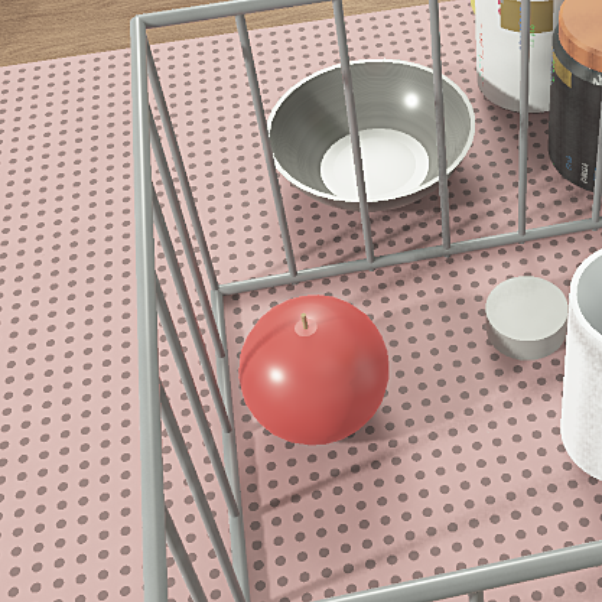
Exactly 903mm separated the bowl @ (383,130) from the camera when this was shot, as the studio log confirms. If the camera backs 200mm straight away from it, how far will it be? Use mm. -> 1103mm
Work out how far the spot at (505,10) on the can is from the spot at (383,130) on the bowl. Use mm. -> About 142mm
